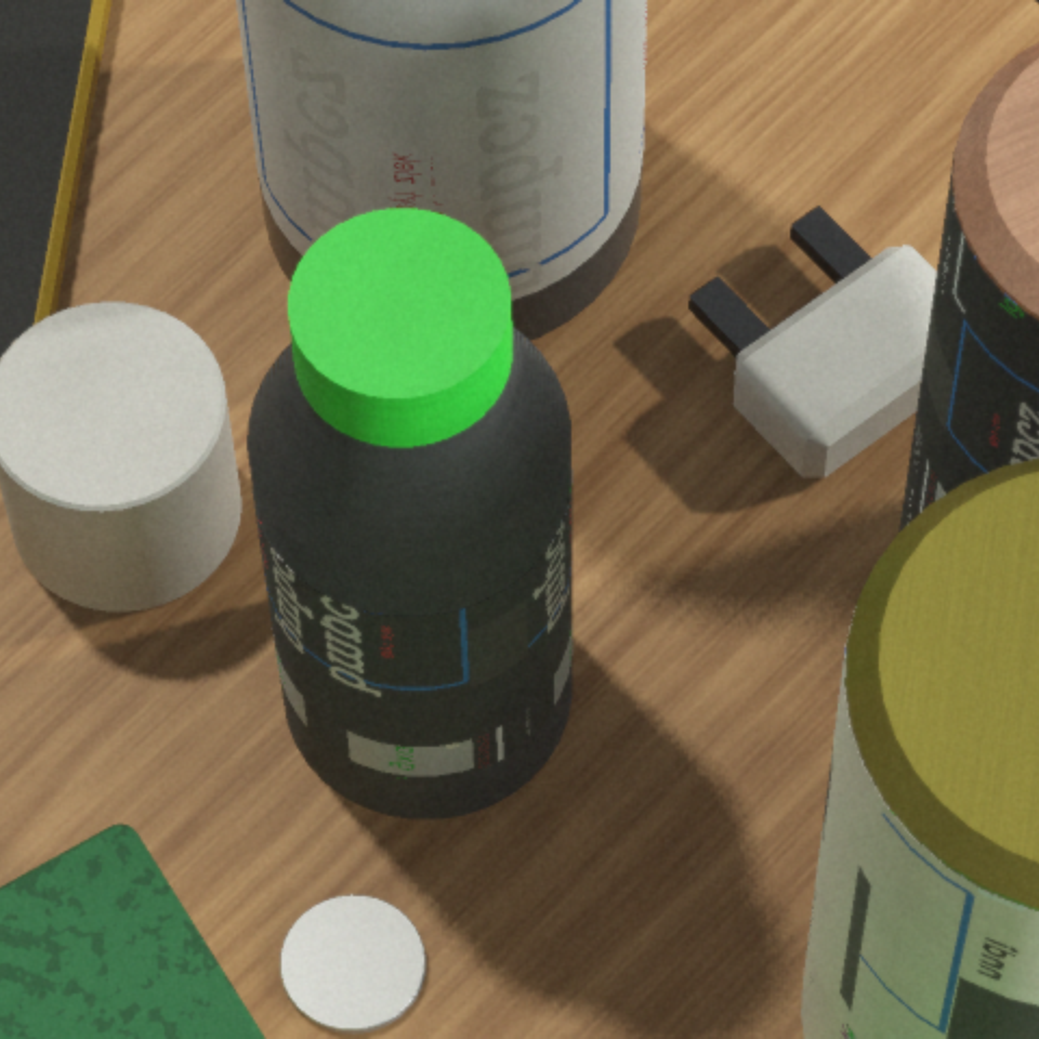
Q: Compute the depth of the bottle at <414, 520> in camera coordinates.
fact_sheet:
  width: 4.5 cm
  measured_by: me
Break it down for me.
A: Actual span ≈ 4.5 cm, as given
Edges: (257, 515), (571, 512)
Span in pixels = sqrt((571 - 257)^2 + (515 - 512)^2) = 314 px
Focal length ≈ 4060 px
Depth = focal length * actual span / span in pixels = 4060 * 4.5 / 314 = 58.2 cm
